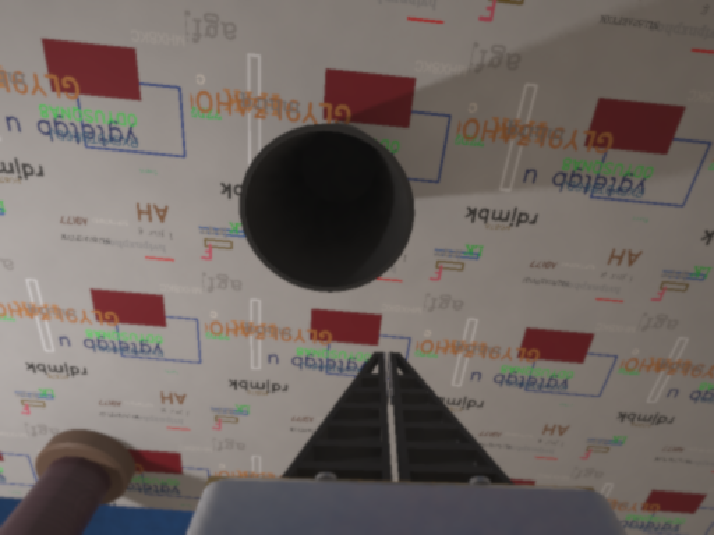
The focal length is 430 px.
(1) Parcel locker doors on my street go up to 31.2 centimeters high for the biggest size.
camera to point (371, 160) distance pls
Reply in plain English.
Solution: Roughly 30.3 centimeters from the viewpoint.
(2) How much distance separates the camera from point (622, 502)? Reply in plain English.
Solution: Depth: 45.9 centimeters.
